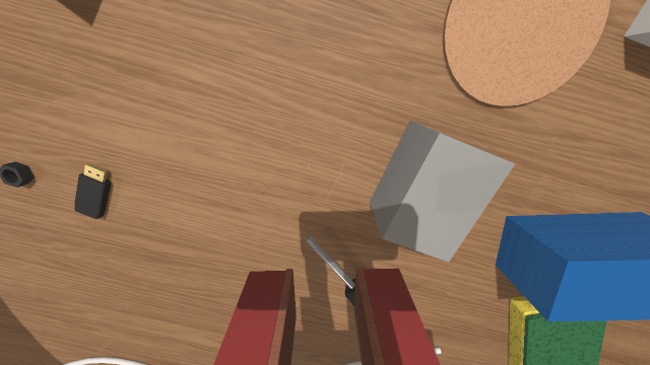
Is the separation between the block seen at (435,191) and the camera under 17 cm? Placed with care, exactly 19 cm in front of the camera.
no
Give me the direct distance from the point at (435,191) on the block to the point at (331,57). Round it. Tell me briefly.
Straight line: 14 cm.
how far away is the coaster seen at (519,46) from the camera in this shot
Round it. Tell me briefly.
The depth is 21 cm.
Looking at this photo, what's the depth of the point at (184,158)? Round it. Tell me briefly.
That's 26 cm.
